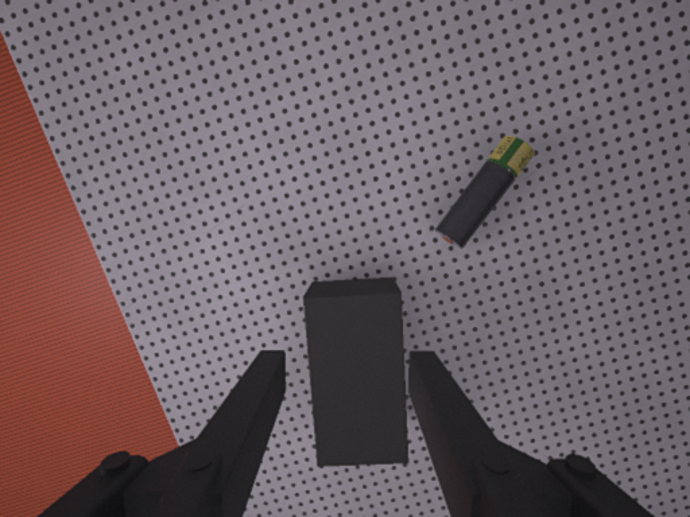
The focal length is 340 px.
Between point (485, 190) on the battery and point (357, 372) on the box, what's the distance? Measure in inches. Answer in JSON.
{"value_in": 5.1}

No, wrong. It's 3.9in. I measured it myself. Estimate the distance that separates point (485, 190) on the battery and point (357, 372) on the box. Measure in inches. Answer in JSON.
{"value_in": 3.9}

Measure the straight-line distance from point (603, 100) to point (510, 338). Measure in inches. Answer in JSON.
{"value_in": 4.9}

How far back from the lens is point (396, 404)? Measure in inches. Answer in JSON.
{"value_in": 5.9}

